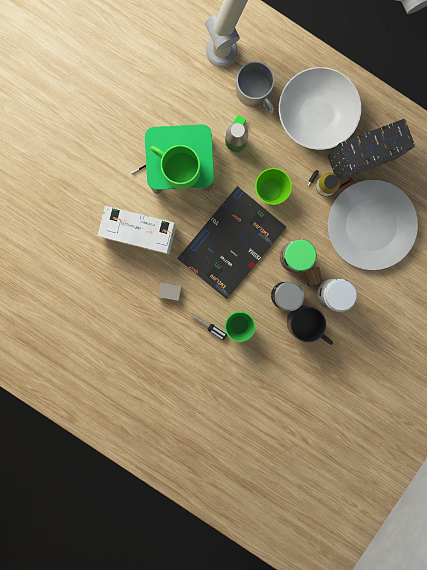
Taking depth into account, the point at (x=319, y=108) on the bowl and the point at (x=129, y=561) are 5ft apart.
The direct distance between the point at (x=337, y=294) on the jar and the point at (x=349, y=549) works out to 2ft.
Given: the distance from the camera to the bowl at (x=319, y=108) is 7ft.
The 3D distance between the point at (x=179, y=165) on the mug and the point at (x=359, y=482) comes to 3ft.
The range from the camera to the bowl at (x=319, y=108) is 7ft.
